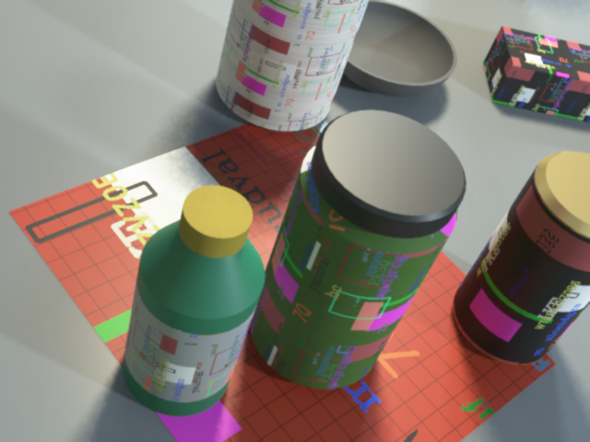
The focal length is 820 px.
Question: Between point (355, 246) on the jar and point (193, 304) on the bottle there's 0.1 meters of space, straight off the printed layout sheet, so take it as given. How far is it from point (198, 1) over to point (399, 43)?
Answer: 0.225 meters.

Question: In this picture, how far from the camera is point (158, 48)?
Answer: 0.822 meters.

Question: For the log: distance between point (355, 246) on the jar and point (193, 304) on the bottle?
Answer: 0.1 meters.

